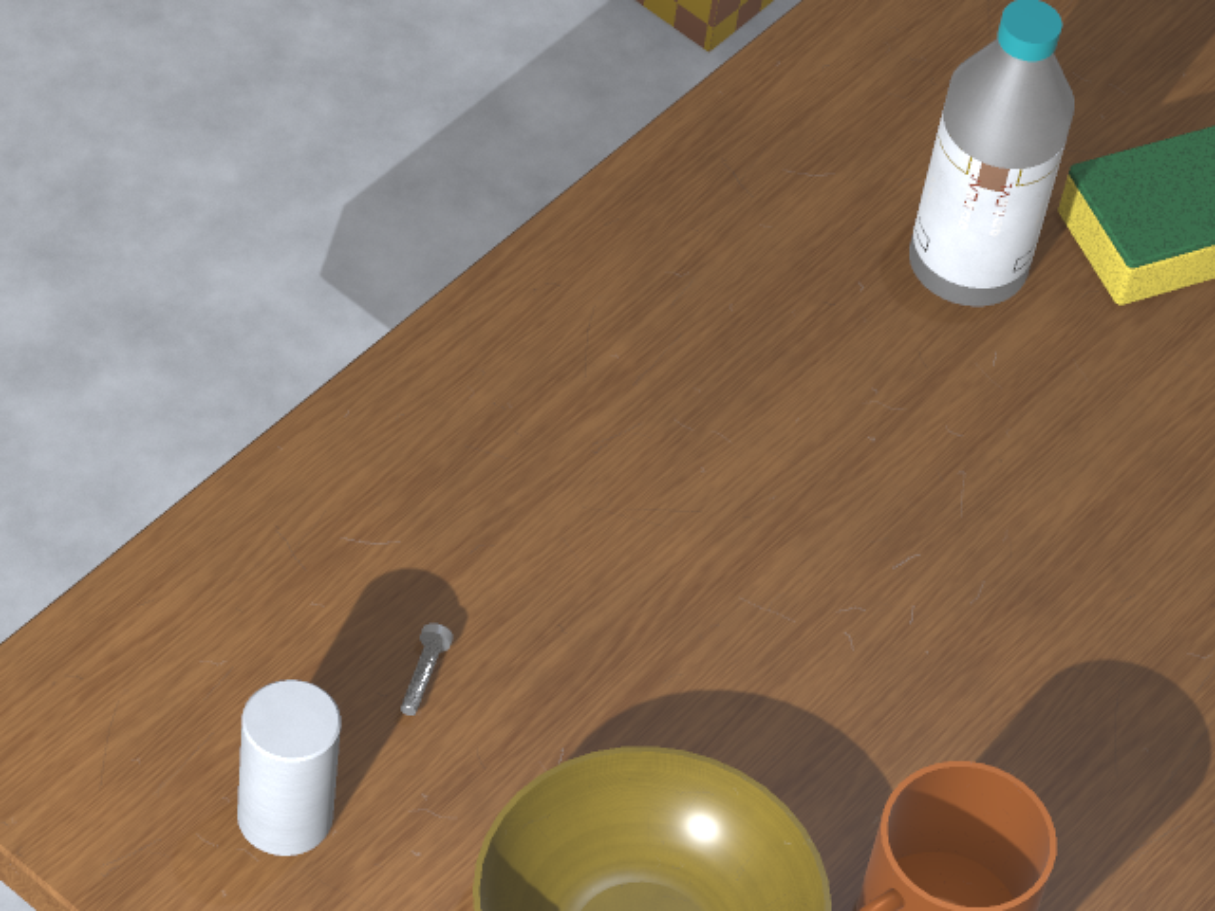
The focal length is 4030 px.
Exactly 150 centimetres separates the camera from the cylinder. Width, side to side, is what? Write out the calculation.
Distance from the camera = 150.0 cm (your figure)
Edge pixels: (239, 765), (336, 770)
Size in pixels = √((336 − 239)² + (770 − 765)²) = 97 px
Physical size = distance from the camera × size in pixels / focal length = 150.0 × 97 / 4030 = 3.6 cm
